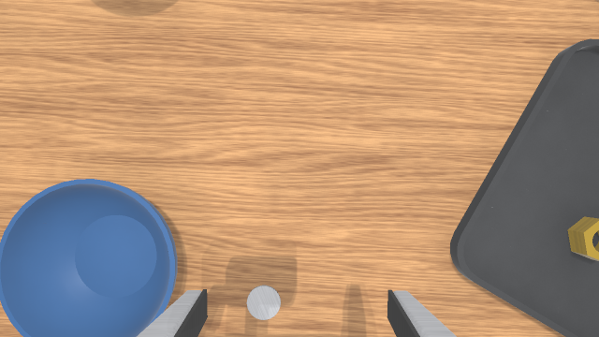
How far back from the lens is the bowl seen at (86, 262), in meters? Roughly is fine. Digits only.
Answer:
0.24
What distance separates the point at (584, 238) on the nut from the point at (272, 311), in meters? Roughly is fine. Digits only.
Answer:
0.21
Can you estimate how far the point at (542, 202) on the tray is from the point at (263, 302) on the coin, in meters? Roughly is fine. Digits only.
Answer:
0.21
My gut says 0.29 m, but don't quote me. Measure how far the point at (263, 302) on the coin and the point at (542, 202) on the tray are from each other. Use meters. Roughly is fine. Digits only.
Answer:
0.21
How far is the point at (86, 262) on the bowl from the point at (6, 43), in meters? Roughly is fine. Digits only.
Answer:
0.17
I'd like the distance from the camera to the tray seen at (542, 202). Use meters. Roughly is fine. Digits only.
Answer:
0.24
